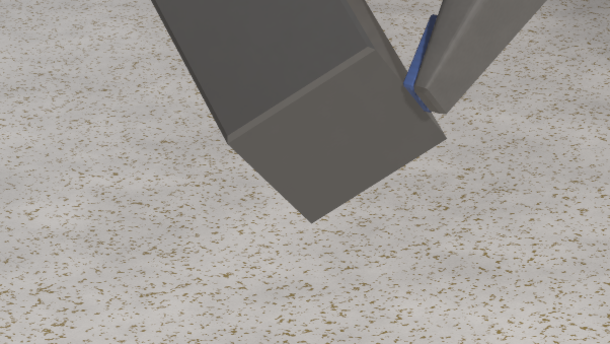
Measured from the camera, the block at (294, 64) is 0.45 m away.
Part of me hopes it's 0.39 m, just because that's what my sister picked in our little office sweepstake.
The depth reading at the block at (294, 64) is 0.45 m.
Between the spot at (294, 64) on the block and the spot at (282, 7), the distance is 0.013 m.
